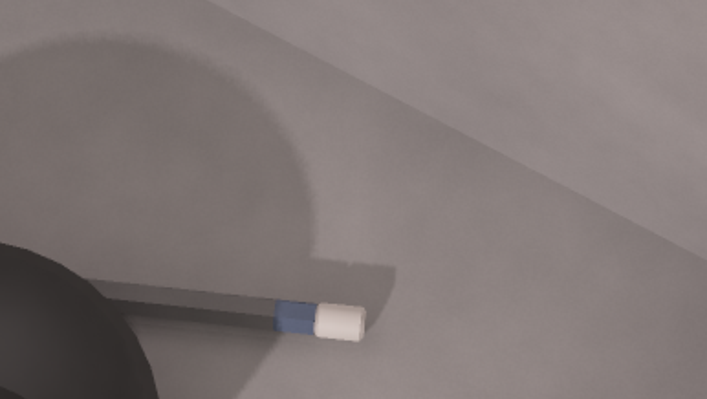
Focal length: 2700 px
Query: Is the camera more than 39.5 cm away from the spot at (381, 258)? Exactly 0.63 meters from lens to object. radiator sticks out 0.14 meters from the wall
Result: Yes.
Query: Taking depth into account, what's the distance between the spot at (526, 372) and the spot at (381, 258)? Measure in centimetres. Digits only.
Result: 4.4
